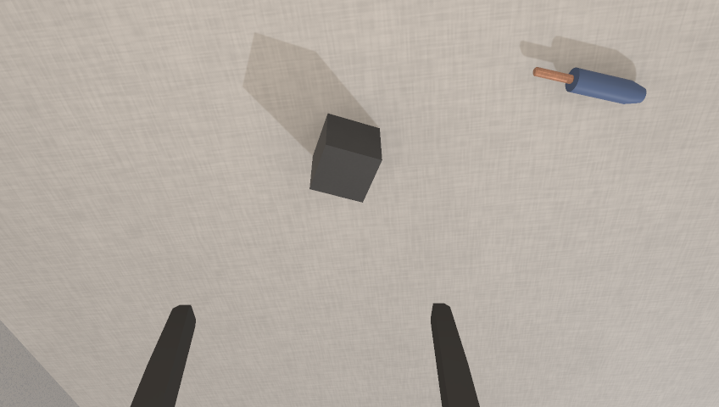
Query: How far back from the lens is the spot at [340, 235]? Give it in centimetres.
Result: approx. 29.6 centimetres
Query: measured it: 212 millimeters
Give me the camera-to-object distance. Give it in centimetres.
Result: 21.2 centimetres
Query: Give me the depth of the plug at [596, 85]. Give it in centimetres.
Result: approx. 16.1 centimetres
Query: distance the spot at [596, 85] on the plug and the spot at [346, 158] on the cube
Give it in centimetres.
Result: approx. 8 centimetres
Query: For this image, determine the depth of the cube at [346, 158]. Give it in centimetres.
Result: approx. 16.4 centimetres
